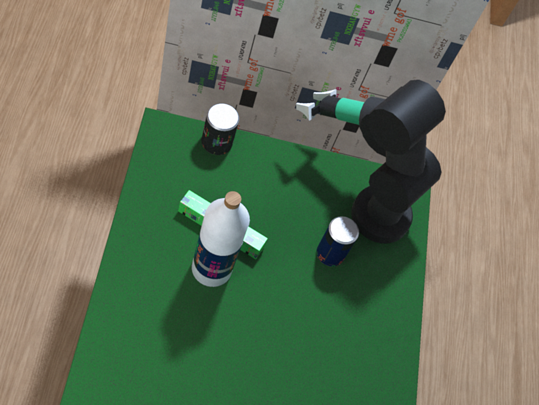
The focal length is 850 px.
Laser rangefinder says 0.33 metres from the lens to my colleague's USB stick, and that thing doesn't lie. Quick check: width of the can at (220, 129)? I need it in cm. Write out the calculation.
Depth: about 191.4 cm
Edges: (204, 125), (235, 133)
Size in the image = sqrt((235 - 204)^2 + (133 - 125)^2) = 32 px
Physical size = depth * size in the image / focal length = 191.4 * 32 / 850 = 7.2 cm
